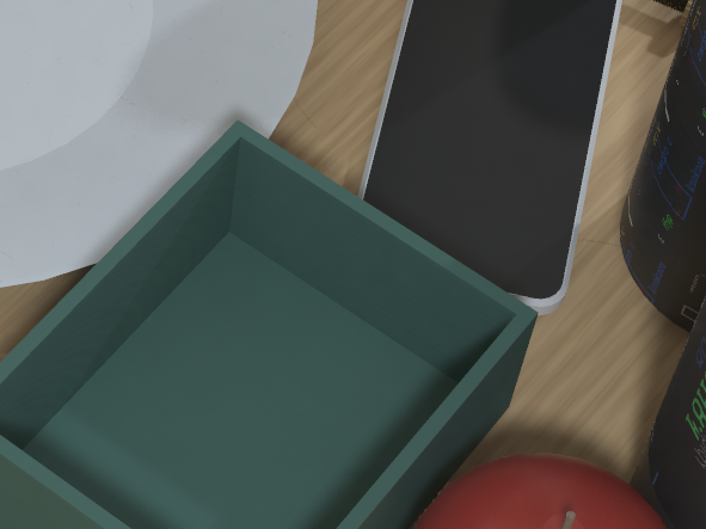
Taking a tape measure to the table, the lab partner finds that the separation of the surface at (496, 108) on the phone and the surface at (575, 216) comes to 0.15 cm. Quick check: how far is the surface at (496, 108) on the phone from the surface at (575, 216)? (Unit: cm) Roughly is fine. About 5 cm, going by the photo. Is 0.15 cm a typo?
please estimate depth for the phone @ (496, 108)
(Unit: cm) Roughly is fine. 85 cm
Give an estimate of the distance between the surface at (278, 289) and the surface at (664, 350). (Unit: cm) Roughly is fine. 12 cm
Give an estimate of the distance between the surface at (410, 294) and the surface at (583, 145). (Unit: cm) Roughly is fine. 10 cm
